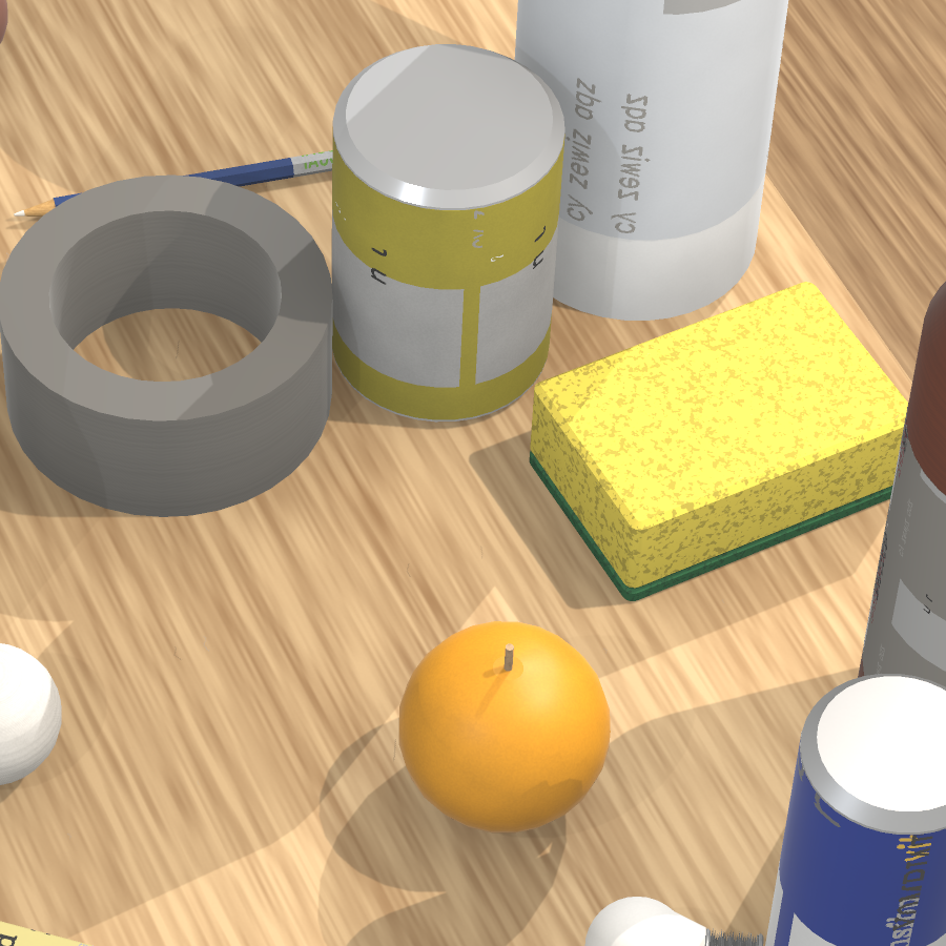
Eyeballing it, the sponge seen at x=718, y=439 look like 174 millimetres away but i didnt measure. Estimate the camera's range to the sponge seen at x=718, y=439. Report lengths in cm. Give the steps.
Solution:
True size ≈ 7.7 cm
Edges: (677, 330), (764, 547)
Size in the image = √((764 − 677)² + (547 − 330)²) = 234 px
Focal length ≈ 3800 px
Distance from the camera = focal length × true size ÷ size in the image = 3800 × 7.7 ÷ 234 = 125.0 cm
